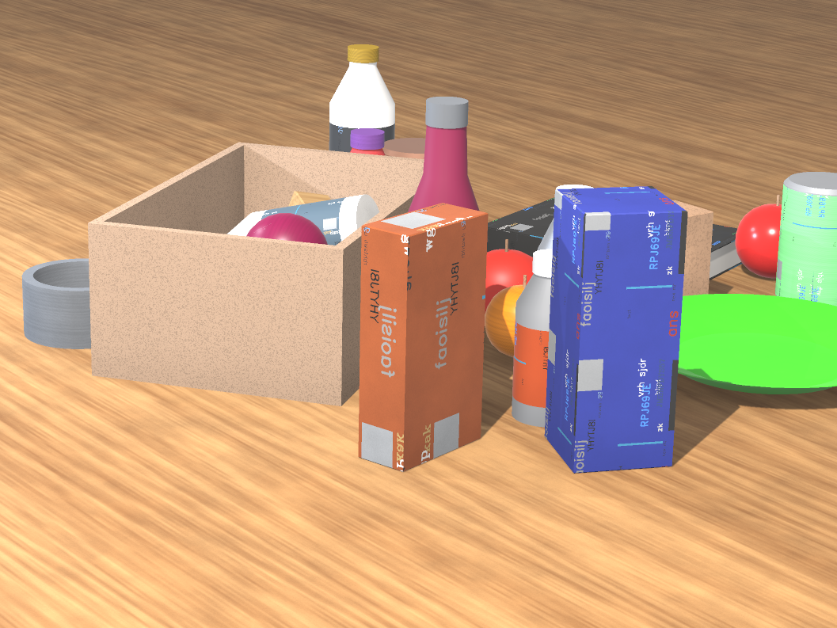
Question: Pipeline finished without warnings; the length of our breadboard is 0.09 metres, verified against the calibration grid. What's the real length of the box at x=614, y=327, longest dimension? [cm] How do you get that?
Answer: Depth ≈ 136.4 cm
Edges: (609, 470), (622, 187)
Size in the image = √((622 - 609)² + (470 - 187)²) = 283 px
Focal length ≈ 1990 px
Physical size = depth · size in the image / focal length = 136.4 · 283 / 1990 = 19.4 cm
